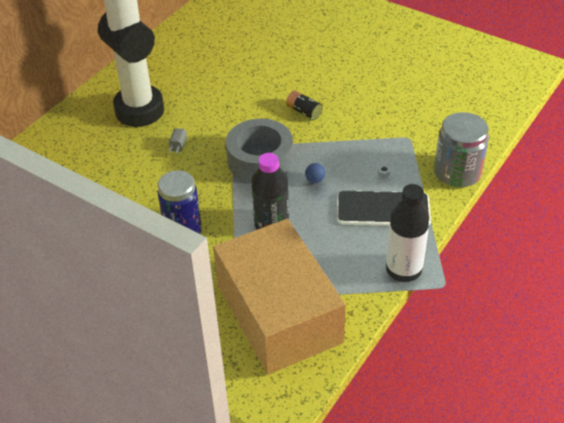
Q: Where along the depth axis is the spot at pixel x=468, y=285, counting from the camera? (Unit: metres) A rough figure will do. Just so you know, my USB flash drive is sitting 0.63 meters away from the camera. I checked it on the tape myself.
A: Depth: 2.3 meters.
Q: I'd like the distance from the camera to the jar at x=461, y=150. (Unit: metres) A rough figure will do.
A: Around 1.4 meters.
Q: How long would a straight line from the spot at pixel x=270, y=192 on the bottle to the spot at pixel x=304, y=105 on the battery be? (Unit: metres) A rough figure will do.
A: My estimate is 0.3 meters.
